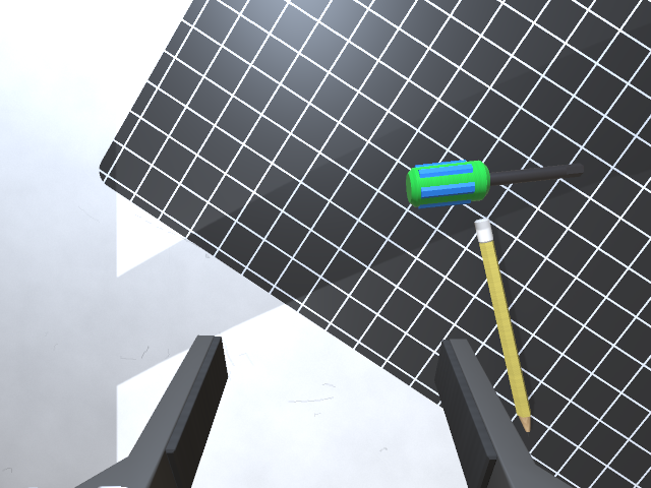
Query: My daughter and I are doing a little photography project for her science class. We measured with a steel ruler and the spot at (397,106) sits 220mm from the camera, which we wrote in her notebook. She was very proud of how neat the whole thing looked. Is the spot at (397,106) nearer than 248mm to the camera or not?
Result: yes
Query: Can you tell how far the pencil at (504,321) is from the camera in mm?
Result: 218
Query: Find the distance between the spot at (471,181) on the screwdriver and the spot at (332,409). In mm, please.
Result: 168
